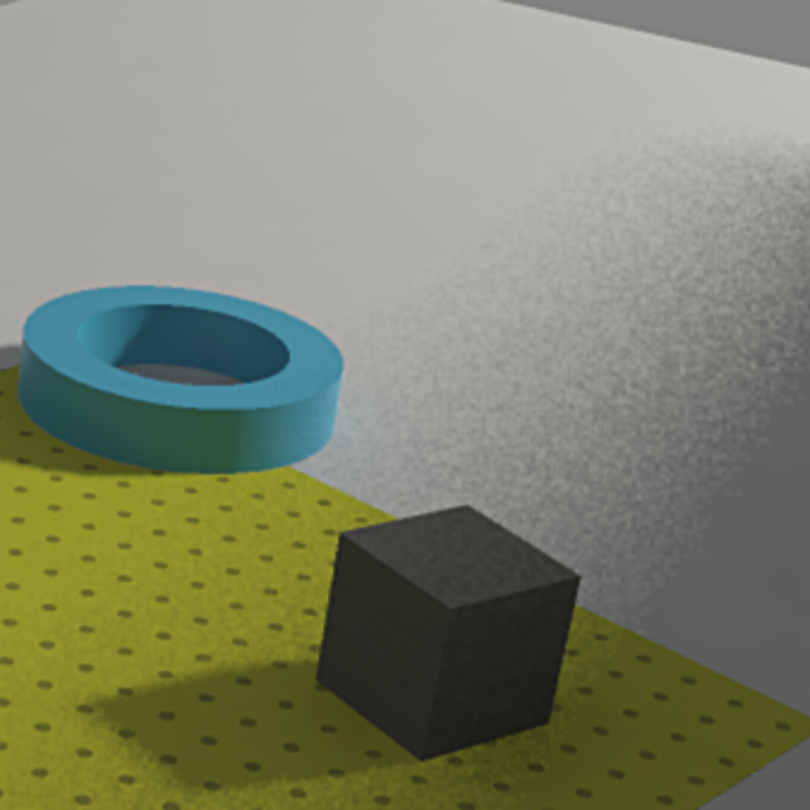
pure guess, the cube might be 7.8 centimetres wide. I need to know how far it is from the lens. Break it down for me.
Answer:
Real size ≈ 6.6 cm
Edges: (328, 614), (564, 653)
Size in pixels = sqrt((564 - 328)^2 + (653 - 614)^2) = 239 px
Focal length ≈ 2220 px
Depth = focal length * real size / size in pixels = 2220 * 6.6 / 239 = 61.3 cm
